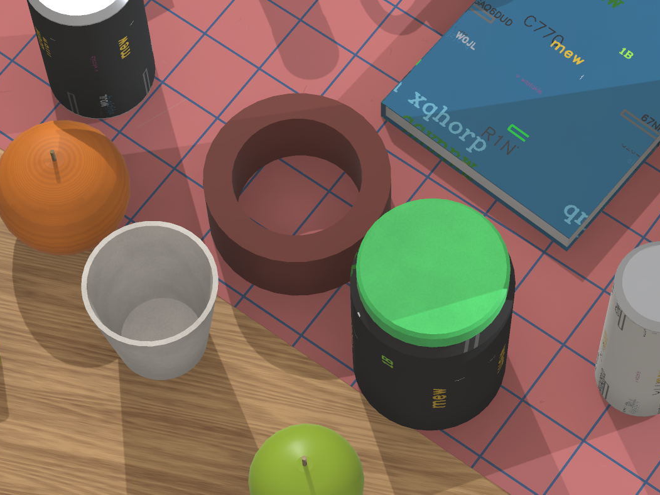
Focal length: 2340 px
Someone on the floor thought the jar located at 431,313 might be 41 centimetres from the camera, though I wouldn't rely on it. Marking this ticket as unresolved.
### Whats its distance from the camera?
123 centimetres.

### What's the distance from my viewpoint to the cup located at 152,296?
138 centimetres.

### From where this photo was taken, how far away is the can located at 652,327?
123 centimetres.

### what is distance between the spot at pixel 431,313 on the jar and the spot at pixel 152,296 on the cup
22 centimetres.

